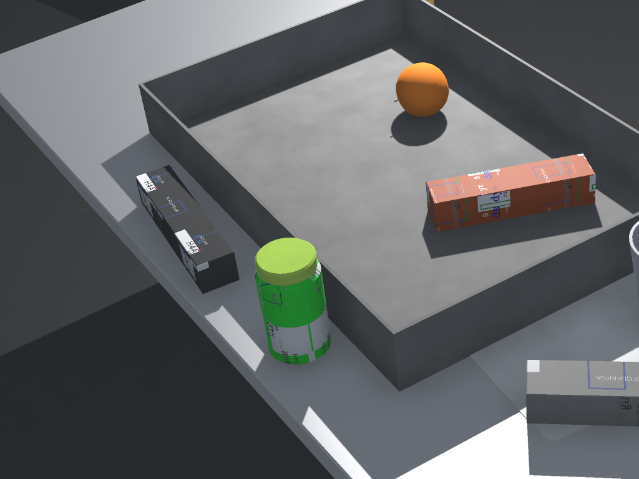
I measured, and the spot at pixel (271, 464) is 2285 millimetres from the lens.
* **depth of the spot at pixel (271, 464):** 2285 millimetres
